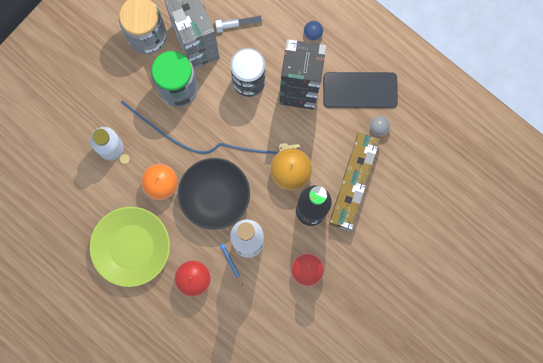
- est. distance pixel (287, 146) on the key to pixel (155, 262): 1 ft
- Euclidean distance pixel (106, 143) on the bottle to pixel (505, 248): 3 ft
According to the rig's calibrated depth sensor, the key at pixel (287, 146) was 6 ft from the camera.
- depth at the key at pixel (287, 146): 6 ft
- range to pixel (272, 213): 6 ft
